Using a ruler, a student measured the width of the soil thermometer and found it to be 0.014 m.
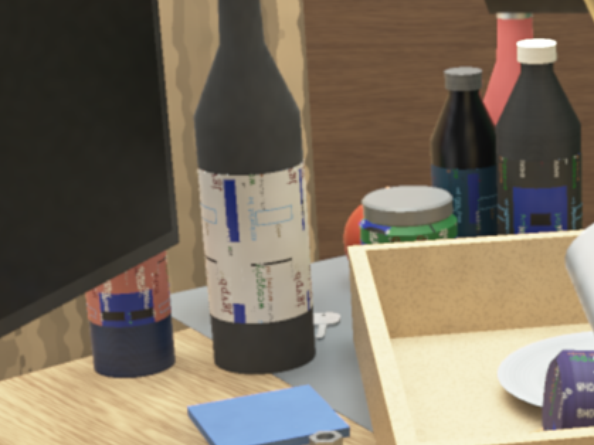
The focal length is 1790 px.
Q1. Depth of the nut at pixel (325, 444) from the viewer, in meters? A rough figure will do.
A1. 1.16 m

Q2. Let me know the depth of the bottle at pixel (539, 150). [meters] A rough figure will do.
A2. 1.37 m

